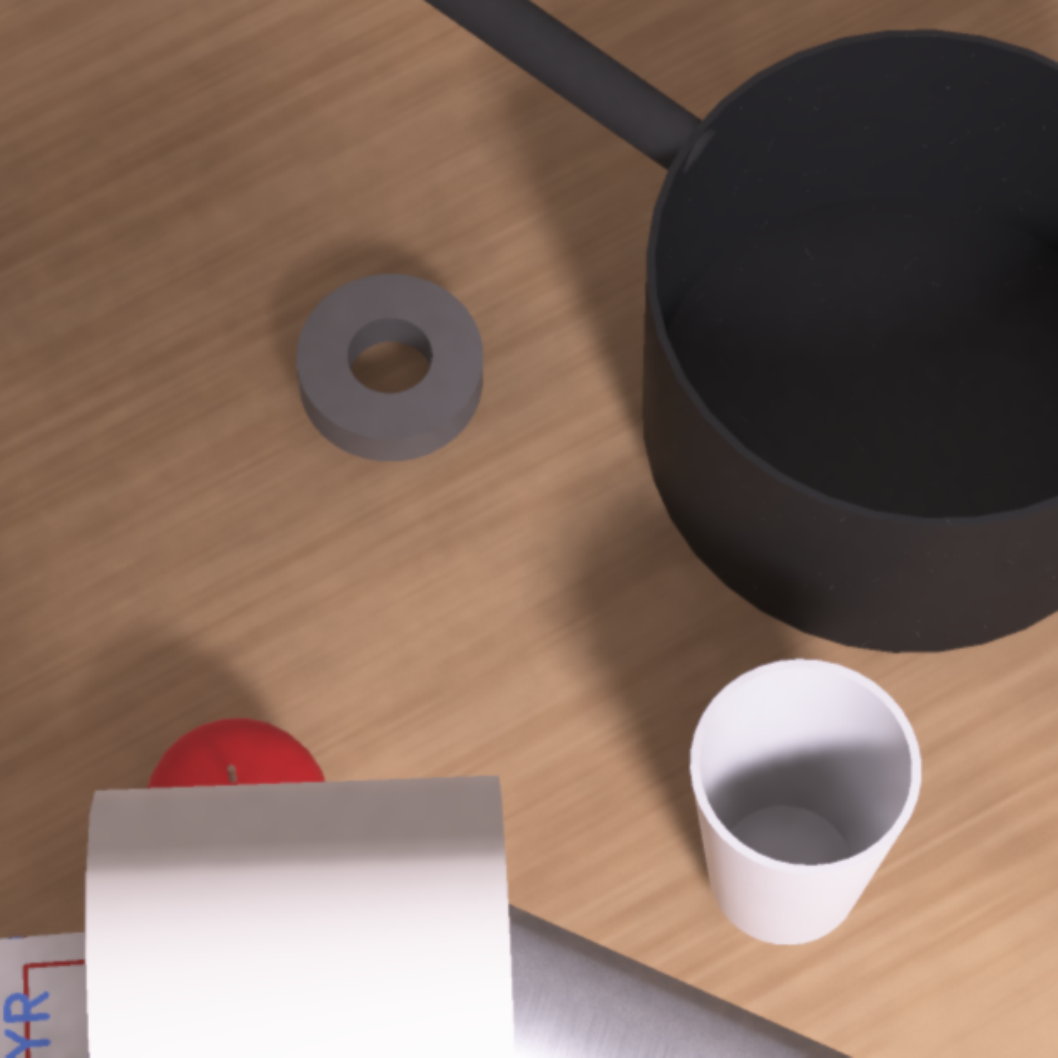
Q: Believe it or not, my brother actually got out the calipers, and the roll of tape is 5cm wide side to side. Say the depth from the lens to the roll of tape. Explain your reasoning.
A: Physical size ~ 5.0 cm (given)
Opposite edges: (298, 367), (482, 367)
Apparent size = 482 - 298 = 184 px
Focal length ~ 4060 px
Depth = focal length * physical size / apparent size = 4060 * 5.0 / 184 = 110.3 cm
